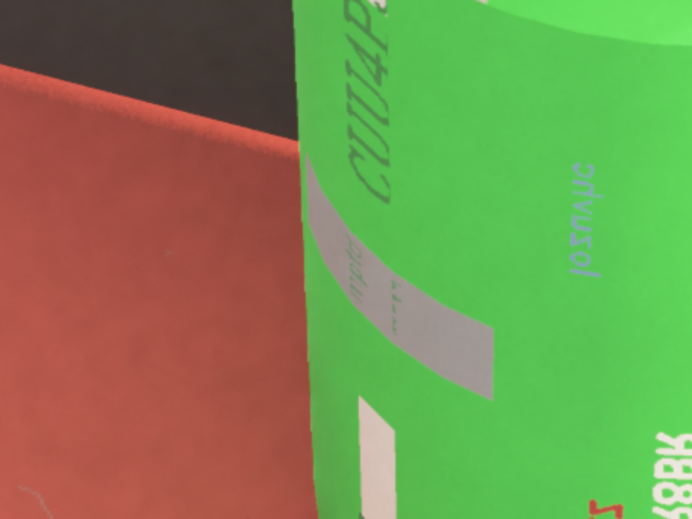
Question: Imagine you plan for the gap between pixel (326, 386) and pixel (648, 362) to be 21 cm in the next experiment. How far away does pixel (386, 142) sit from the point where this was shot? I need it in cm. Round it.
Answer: 35

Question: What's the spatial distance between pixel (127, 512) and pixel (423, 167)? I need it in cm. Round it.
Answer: 10

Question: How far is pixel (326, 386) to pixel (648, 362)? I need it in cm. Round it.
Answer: 5

